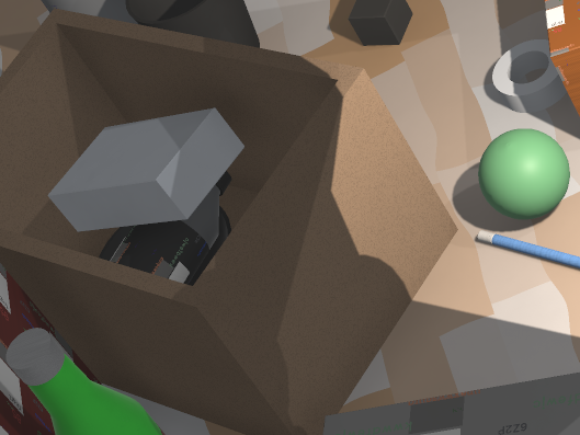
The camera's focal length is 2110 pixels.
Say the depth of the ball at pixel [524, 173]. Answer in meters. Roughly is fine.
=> 1.4 m
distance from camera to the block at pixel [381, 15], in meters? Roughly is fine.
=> 1.6 m
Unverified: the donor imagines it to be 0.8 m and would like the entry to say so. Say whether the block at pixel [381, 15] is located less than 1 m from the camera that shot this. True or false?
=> False
